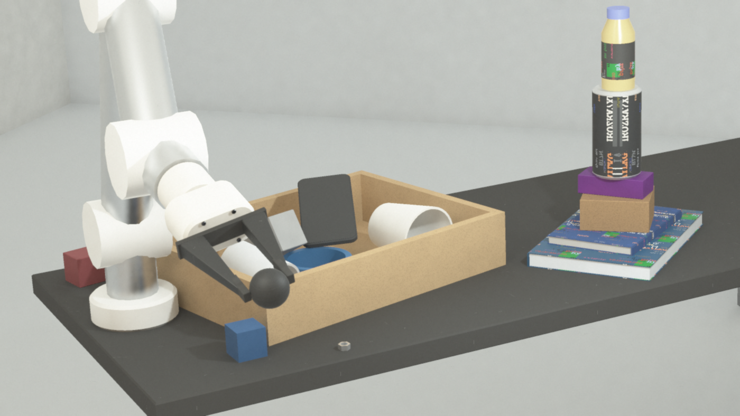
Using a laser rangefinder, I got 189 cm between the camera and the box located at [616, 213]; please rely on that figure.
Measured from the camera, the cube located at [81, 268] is 187 cm away.
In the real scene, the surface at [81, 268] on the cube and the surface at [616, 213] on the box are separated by 61 cm, point to point.
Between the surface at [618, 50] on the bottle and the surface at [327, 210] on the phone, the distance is 37 cm.
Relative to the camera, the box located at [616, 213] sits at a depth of 189 cm.
